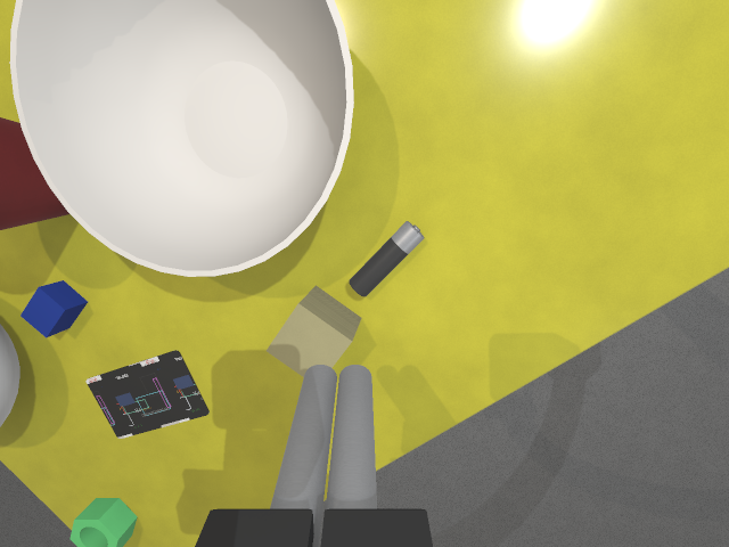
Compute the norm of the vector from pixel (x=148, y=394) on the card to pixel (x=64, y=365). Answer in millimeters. ~70 millimetres
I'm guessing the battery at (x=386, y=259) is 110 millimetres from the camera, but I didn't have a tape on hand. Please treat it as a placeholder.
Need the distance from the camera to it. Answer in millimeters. ~201 millimetres
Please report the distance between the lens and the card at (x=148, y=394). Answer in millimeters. ~264 millimetres
